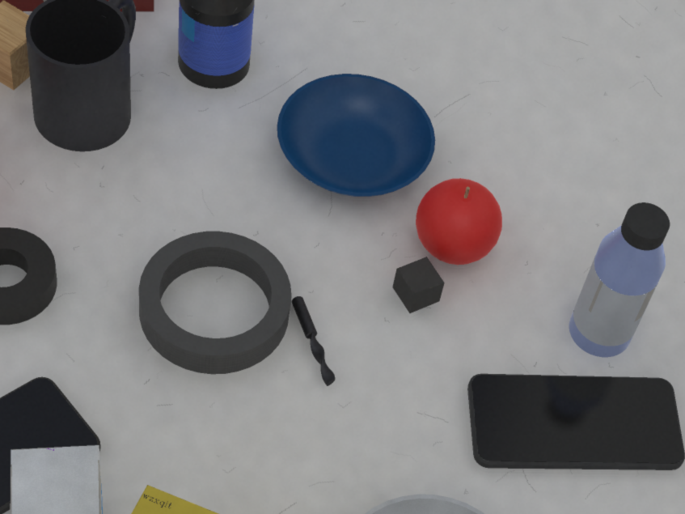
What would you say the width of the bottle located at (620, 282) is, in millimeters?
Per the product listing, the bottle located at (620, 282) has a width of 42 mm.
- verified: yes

42 mm.

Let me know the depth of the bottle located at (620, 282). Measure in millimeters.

943 mm.

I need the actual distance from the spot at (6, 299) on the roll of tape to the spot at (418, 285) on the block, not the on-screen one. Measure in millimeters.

254 mm.

